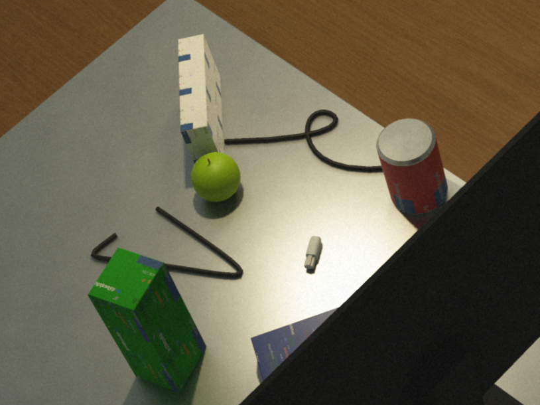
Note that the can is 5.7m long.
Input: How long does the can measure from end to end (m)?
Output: 5.7m can't be right. It looks like about 0.13m.
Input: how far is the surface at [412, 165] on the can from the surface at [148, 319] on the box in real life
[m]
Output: 0.38m
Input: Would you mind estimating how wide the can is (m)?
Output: 0.07m
